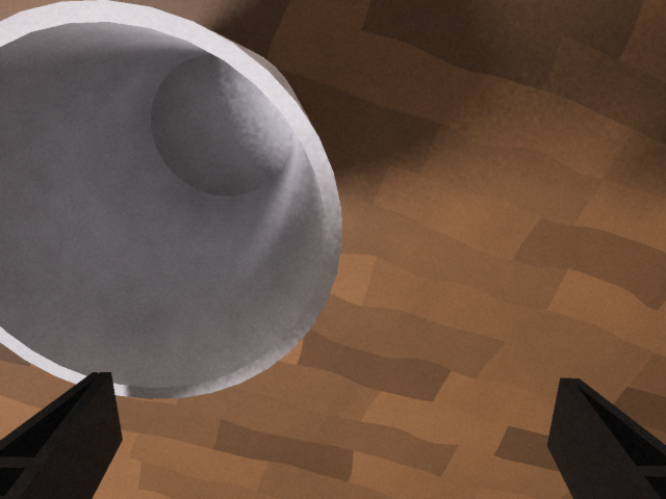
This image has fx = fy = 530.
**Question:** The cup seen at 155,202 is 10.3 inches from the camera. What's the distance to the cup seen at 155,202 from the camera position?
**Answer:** The answer is 10.3 inches.

